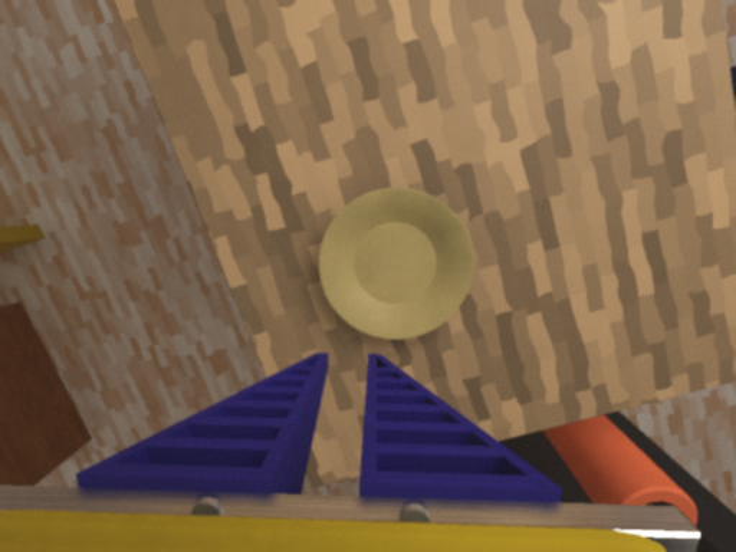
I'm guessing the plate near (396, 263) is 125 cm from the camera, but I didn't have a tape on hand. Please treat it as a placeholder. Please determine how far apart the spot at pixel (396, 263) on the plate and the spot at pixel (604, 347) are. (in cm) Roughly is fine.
24
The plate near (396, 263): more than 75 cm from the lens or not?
No.
